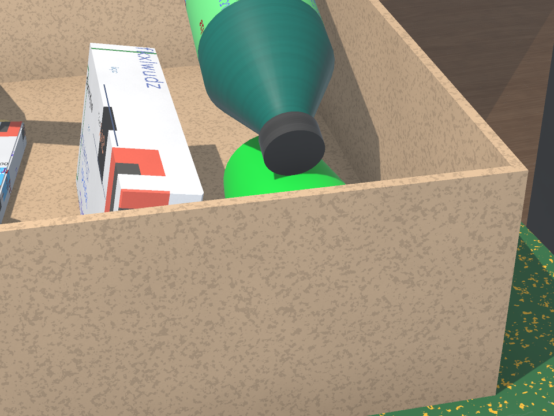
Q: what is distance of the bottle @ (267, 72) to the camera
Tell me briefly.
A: The camera depth at the bottle @ (267, 72) is 51.2cm.
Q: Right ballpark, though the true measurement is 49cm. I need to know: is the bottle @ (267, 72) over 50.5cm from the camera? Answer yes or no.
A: No.
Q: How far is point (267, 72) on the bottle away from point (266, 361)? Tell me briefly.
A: From point (267, 72) on the bottle to point (266, 361) it is 13.7cm.
